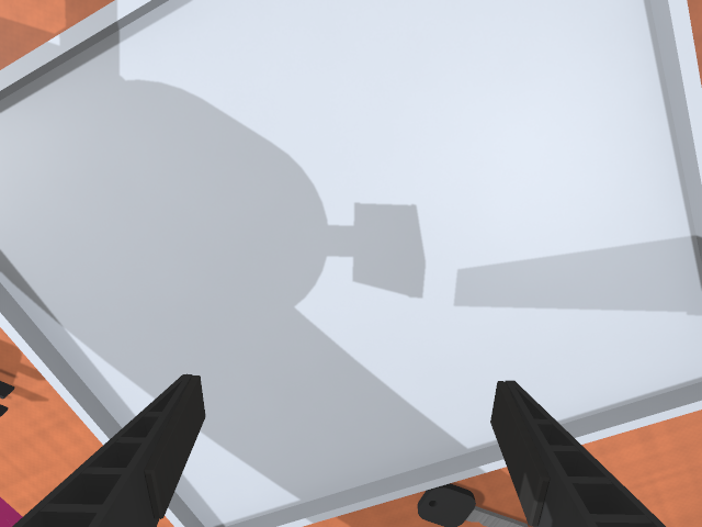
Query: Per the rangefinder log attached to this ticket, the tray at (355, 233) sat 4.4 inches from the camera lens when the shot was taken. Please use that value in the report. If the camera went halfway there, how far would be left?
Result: 2.2 inches
